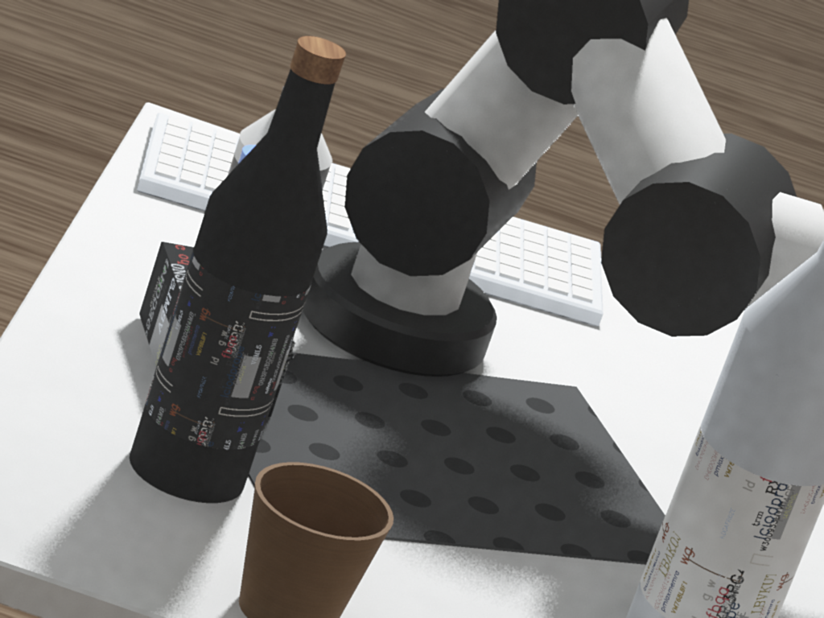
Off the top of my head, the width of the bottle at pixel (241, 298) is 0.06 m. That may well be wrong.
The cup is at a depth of 2.08 m.
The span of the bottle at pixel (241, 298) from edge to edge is 0.08 m.
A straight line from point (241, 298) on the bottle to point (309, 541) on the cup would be 0.18 m long.
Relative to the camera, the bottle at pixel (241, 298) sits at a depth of 2.18 m.
